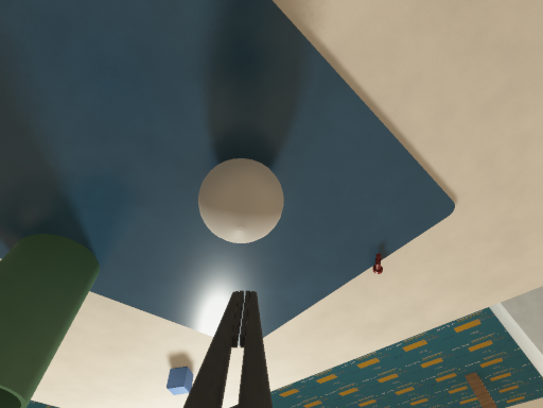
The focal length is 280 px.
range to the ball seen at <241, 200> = 163 millimeters
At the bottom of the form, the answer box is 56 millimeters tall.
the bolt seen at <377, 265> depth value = 273 millimeters
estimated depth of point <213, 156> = 202 millimeters
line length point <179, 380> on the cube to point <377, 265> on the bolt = 300 millimeters
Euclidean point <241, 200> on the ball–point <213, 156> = 55 millimeters
